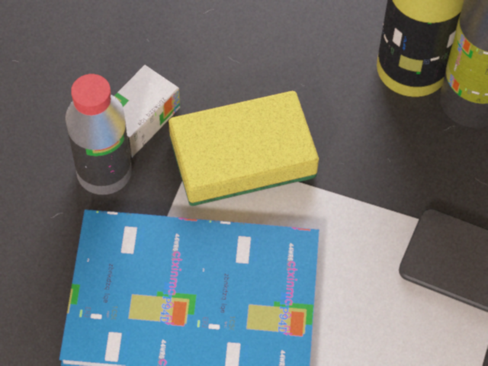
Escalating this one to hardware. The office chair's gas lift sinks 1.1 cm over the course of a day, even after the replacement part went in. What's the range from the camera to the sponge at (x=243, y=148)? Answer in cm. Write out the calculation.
Real size ≈ 11.5 cm
Endpoints: (177, 163), (309, 132)
Apparent size = sqrt((309 - 177)^2 + (163 - 132)^2) = 136 px
Focal length ≈ 1320 px
Distance = focal length * real size / apparent size = 1320 * 11.5 / 136 = 111.6 cm
